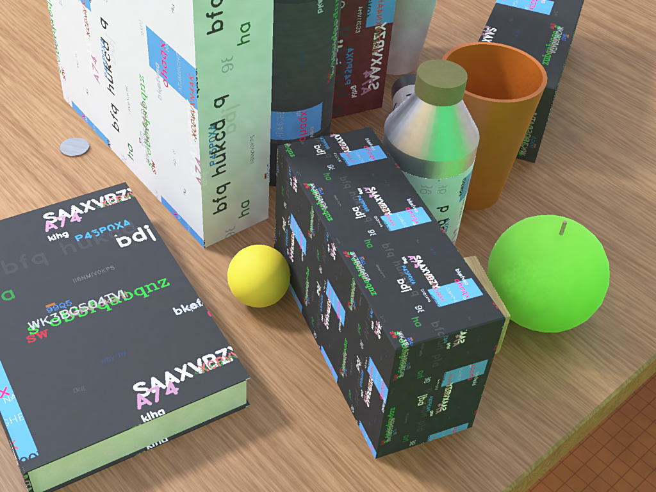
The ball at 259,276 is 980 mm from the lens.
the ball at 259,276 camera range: 980 mm
